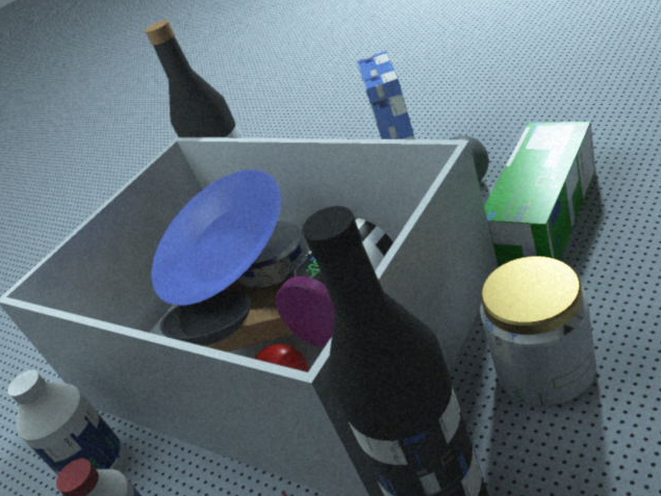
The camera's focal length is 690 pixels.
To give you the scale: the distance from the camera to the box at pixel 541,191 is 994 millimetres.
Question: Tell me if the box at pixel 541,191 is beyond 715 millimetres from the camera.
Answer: yep

